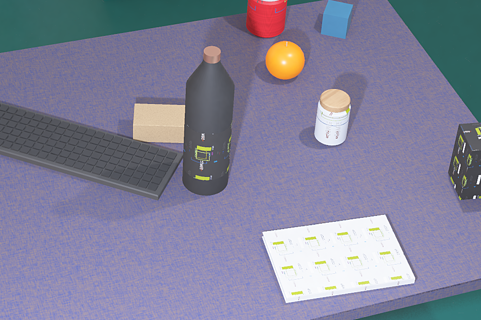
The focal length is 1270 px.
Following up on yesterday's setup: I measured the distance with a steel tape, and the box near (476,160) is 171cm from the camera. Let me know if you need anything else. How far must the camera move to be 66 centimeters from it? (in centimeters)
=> 105
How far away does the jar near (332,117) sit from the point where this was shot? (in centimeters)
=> 179
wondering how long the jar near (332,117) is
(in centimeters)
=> 8
